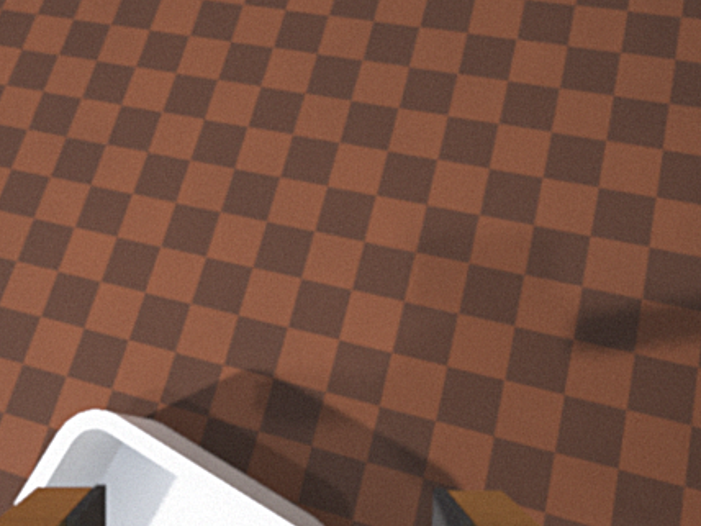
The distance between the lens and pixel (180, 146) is 11.4 in.
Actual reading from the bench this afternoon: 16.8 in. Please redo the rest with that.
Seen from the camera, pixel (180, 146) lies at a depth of 16.8 in.
